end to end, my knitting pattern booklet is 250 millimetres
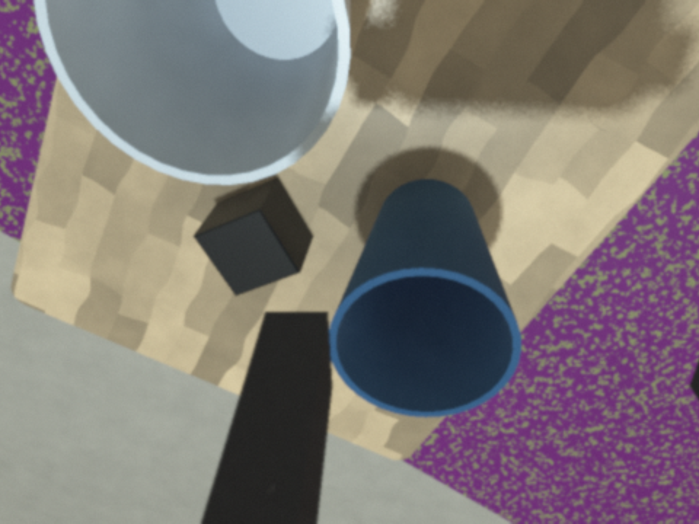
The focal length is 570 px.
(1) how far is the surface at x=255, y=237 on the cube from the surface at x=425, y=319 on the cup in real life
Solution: Around 86 millimetres
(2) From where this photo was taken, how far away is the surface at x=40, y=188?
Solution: Around 306 millimetres
